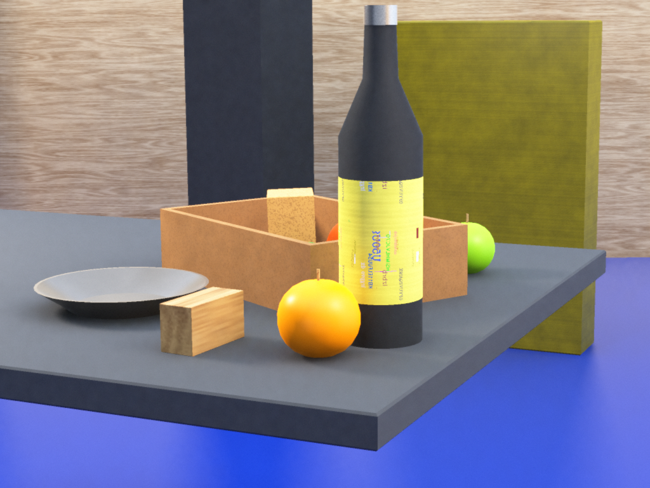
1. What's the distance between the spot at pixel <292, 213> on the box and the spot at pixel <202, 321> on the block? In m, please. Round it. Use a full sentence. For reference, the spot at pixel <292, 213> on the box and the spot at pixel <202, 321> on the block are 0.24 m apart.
The spot at pixel <292, 213> on the box and the spot at pixel <202, 321> on the block are 0.24 m apart.
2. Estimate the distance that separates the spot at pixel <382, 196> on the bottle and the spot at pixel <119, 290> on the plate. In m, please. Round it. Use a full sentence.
From the spot at pixel <382, 196> on the bottle to the spot at pixel <119, 290> on the plate it is 0.34 m.
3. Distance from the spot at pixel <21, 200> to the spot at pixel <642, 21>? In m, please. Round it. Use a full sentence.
The Euclidean distance from the spot at pixel <642, 21> to the spot at pixel <21, 200> measures 2.12 m.
